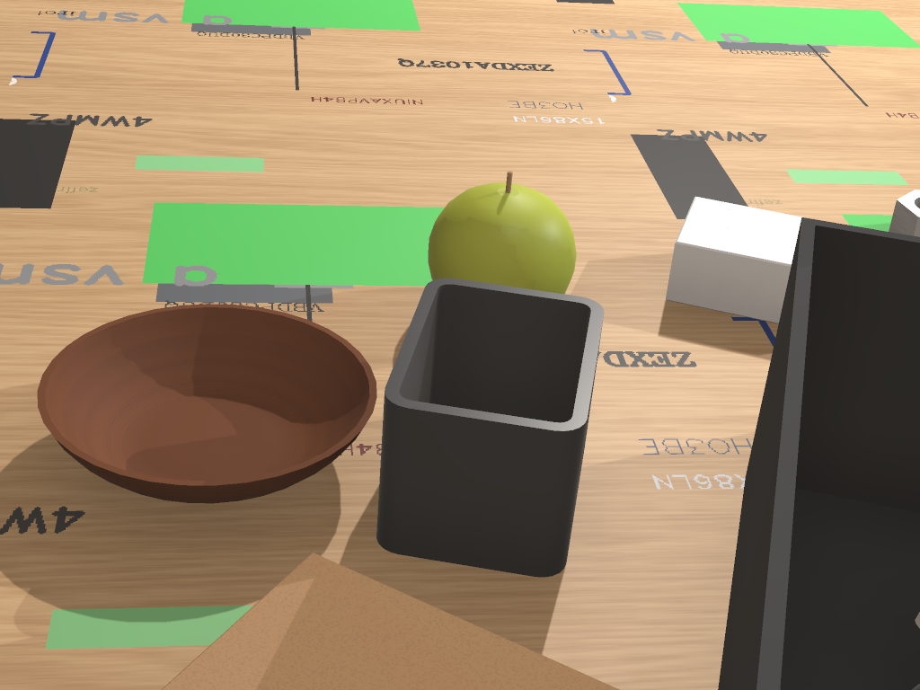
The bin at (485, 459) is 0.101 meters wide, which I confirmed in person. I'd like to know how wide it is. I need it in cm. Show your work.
True size ≈ 10.1 cm (from the question)
So the width is 10.1 cm.
